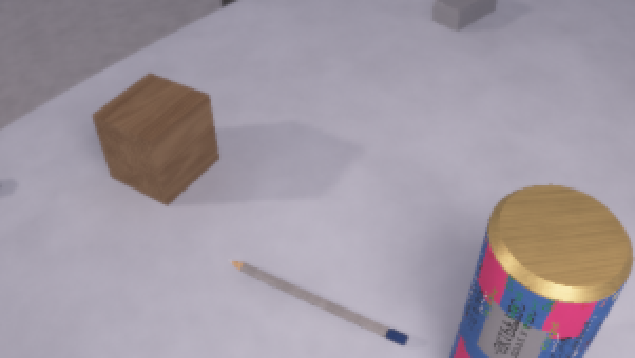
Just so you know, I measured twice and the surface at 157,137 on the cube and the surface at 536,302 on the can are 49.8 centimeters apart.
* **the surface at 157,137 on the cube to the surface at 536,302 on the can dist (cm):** 49.8
